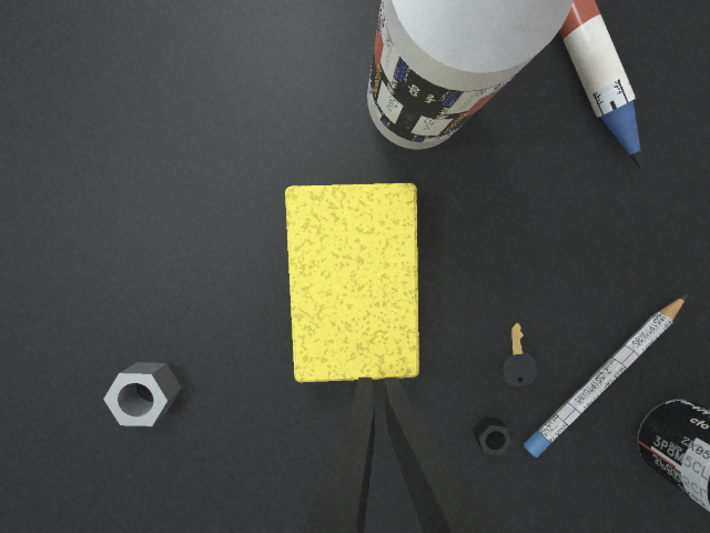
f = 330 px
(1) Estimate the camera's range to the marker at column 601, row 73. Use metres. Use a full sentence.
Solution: The camera is separated from the marker at column 601, row 73 by 0.183 metres.
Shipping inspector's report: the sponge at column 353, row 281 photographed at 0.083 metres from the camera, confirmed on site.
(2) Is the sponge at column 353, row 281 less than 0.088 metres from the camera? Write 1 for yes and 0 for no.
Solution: 1
